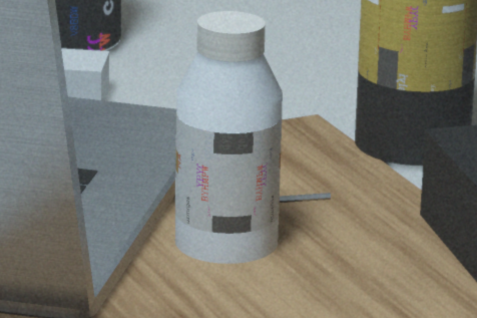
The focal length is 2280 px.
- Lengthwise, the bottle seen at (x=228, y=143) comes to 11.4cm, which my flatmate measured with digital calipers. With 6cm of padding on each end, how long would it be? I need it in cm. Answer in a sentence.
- That would be 23.4cm.
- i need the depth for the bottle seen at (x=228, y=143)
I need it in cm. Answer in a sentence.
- The distance from the camera to the bottle seen at (x=228, y=143) is 101.5cm.
